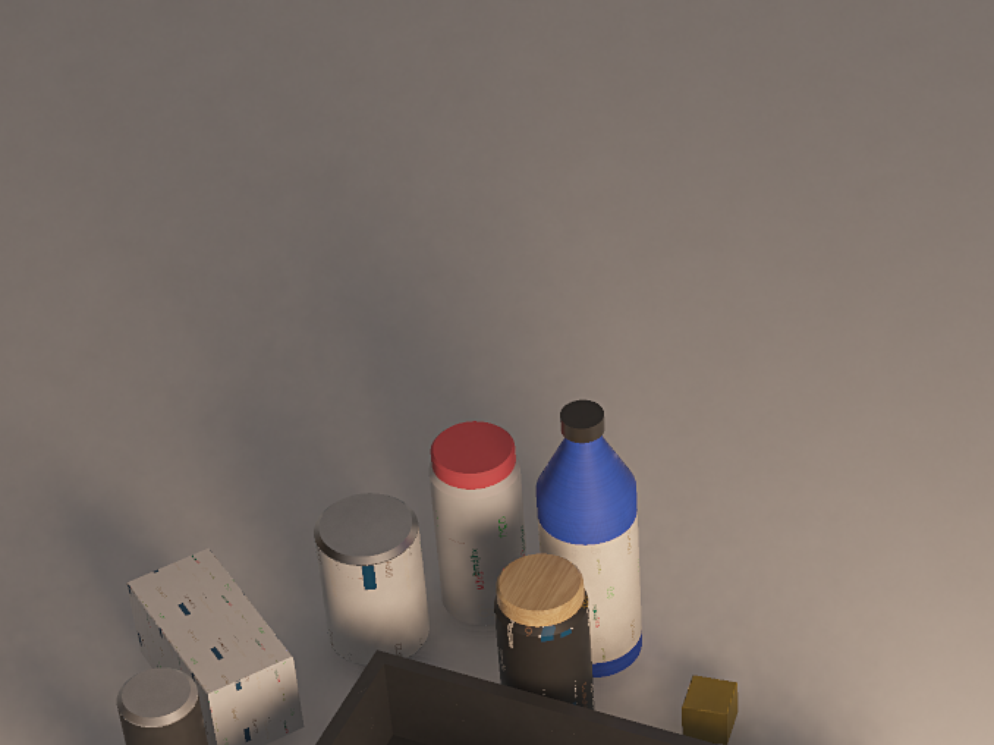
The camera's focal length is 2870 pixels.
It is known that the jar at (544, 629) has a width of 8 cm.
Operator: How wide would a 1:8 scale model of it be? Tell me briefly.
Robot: That comes to 1 cm.
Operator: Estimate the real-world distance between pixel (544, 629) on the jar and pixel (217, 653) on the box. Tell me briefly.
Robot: Between pixel (544, 629) on the jar and pixel (217, 653) on the box, the distance is 30 cm.
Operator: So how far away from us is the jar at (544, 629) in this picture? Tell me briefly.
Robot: Relative to the camera, the jar at (544, 629) sits at a depth of 247 cm.
